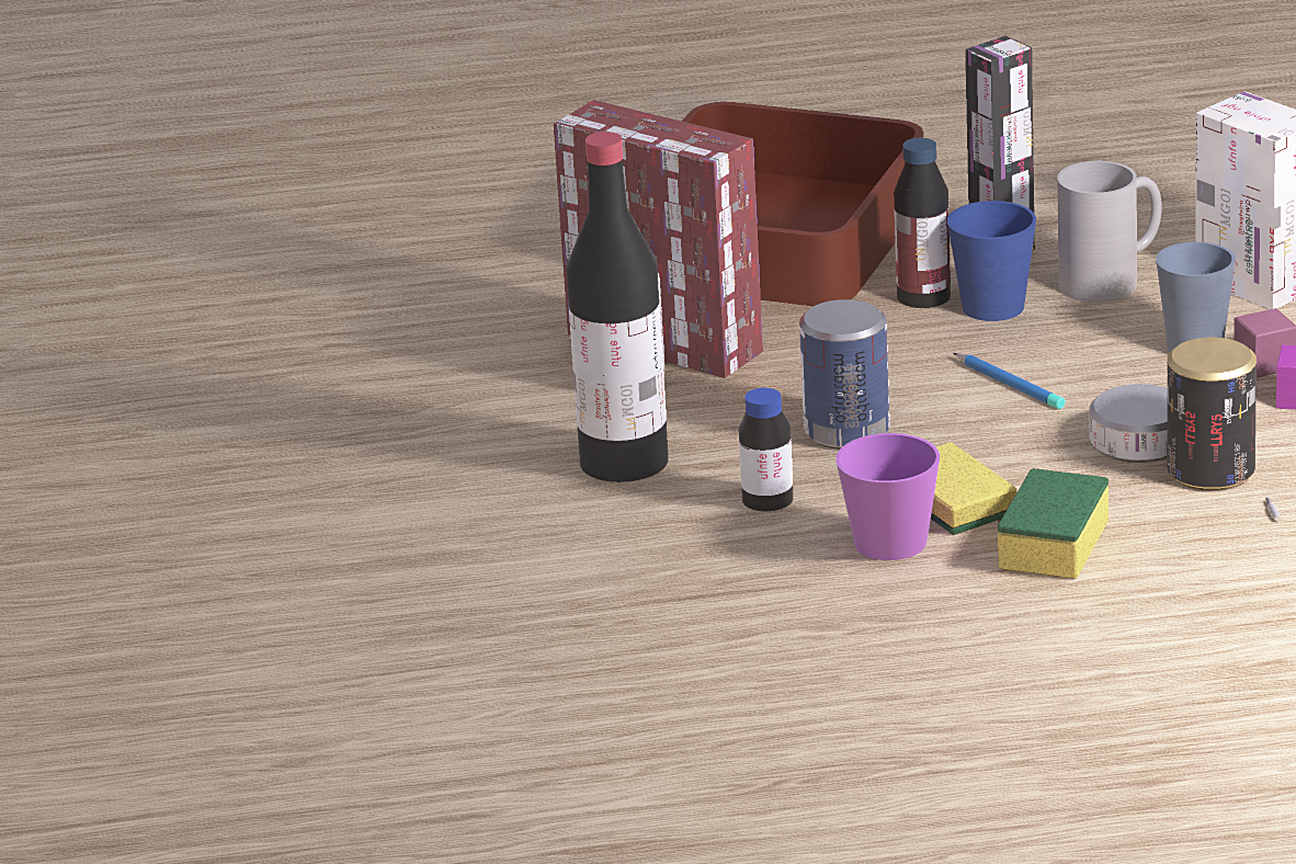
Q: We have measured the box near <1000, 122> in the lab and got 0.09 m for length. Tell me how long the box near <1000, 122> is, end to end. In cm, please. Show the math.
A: Physical span ≈ 9.0 cm (your figure)
There's nothing to calculate: the length is 9.0 cm.
